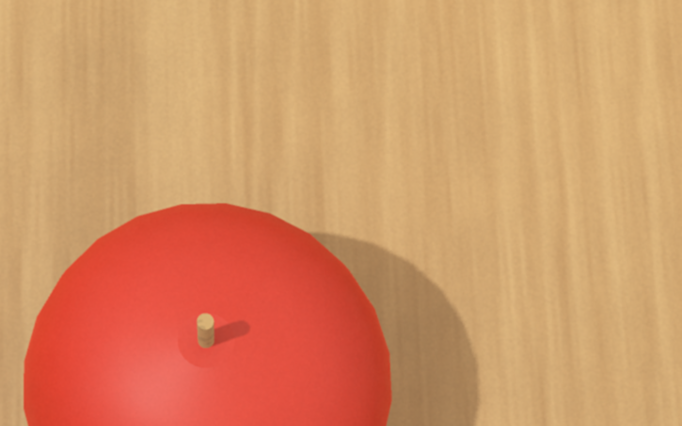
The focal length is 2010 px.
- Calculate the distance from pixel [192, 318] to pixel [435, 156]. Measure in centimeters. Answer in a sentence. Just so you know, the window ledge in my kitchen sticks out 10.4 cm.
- From pixel [192, 318] to pixel [435, 156] it is 8.6 cm.
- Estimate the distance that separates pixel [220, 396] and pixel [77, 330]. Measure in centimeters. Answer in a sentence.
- In the real scene, pixel [220, 396] and pixel [77, 330] are separated by 2.6 cm, point to point.
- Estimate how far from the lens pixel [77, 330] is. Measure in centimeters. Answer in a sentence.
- The depth of pixel [77, 330] is 31.2 cm.
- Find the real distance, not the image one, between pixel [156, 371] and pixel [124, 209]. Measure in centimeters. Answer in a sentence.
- The vector from pixel [156, 371] to pixel [124, 209] has a length of 7.2 cm.
